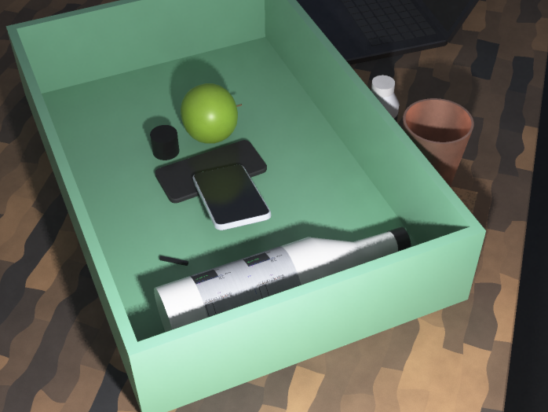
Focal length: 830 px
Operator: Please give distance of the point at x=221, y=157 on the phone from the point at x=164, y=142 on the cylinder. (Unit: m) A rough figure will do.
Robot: 0.08
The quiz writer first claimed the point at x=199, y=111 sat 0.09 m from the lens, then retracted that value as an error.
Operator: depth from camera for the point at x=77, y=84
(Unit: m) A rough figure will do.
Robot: 1.27
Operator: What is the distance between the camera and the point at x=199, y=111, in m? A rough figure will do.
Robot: 1.12
